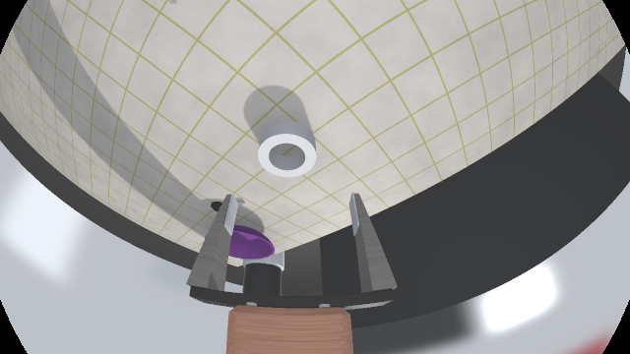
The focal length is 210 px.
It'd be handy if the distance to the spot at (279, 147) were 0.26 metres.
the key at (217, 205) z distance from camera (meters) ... 0.256
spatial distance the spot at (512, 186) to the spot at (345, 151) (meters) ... 0.56
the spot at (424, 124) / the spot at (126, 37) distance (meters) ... 0.279
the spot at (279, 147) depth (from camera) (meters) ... 0.196
